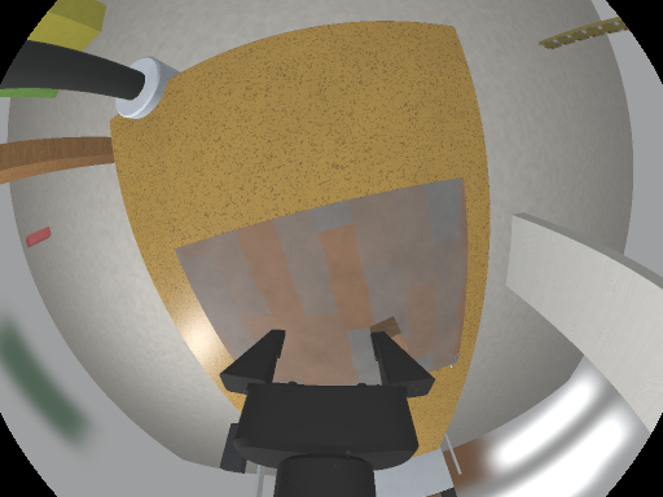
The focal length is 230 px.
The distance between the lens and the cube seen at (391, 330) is 11.5 inches.
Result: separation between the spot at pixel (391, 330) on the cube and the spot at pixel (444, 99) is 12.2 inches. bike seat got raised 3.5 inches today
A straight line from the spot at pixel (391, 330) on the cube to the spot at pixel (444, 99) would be 12.2 inches long.
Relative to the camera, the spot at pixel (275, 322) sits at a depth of 12.3 inches.
